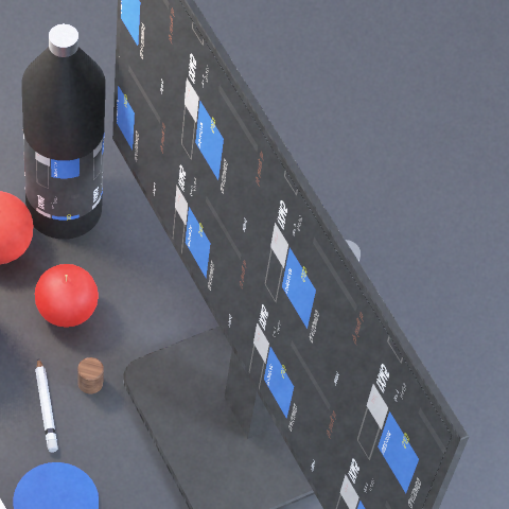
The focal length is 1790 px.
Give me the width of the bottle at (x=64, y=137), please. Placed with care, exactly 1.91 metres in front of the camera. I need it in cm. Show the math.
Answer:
Depth = 191.0 cm, as given
Opposite edges: (23, 132), (103, 132)
Apparent span = 103 − 23 = 80 px
Physical span = depth × apparent span / focal length = 191.0 × 80 / 1790 = 8.5 cm
